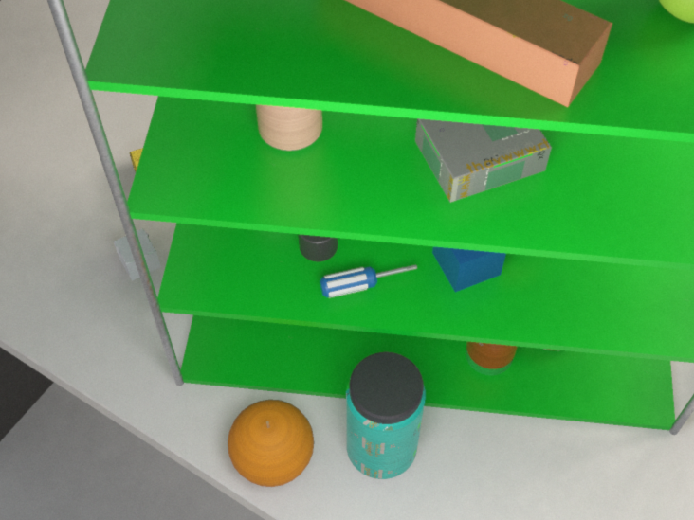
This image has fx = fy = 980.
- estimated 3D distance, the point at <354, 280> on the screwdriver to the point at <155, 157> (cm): 21.1
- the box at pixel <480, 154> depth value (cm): 76.4
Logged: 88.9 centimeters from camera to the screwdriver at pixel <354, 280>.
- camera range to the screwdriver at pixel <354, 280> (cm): 88.9
